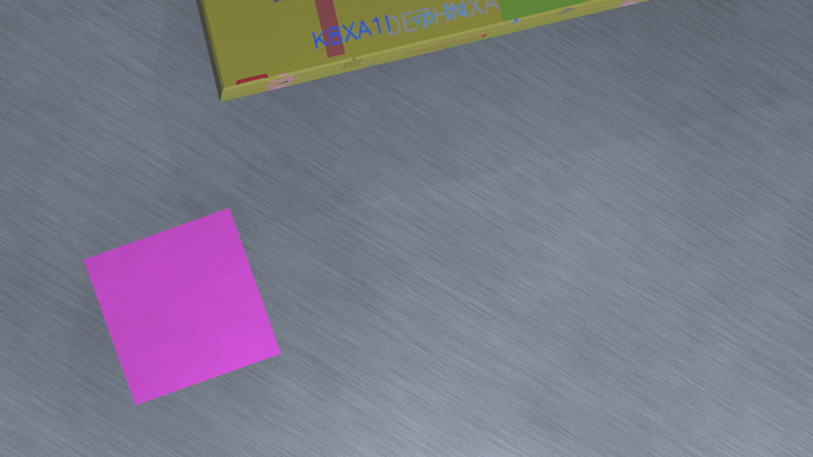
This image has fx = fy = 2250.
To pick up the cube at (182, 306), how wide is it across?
4.1 centimeters
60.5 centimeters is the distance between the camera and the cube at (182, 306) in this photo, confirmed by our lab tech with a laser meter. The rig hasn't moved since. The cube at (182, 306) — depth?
60.5 centimeters
